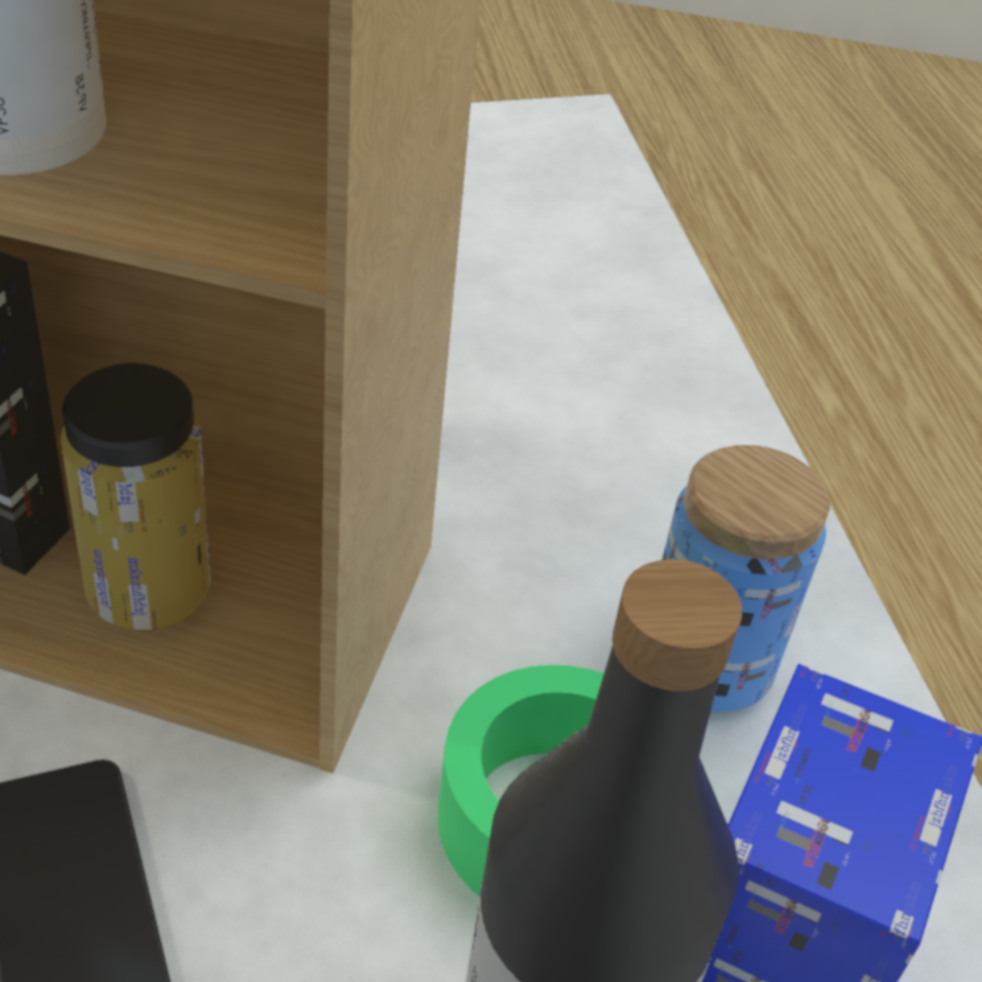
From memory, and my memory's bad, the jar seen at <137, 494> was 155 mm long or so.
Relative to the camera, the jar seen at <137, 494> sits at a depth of 672 mm.
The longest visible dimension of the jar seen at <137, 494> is 136 mm.
